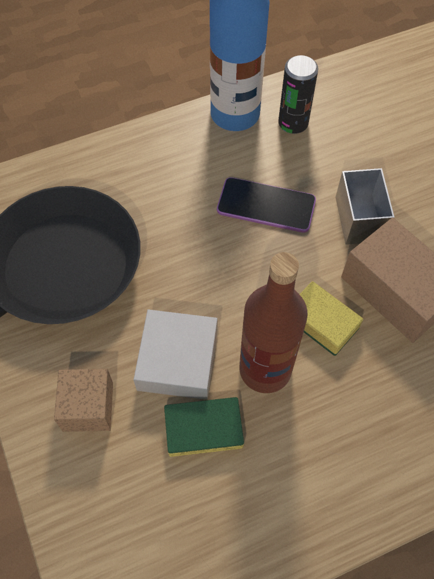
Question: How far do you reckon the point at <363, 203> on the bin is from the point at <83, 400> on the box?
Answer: About 54.7 centimetres

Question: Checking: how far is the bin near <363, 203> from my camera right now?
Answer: About 110.9 centimetres

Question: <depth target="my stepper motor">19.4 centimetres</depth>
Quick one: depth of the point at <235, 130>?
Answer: About 118.2 centimetres

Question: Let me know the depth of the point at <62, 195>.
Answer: About 107.7 centimetres

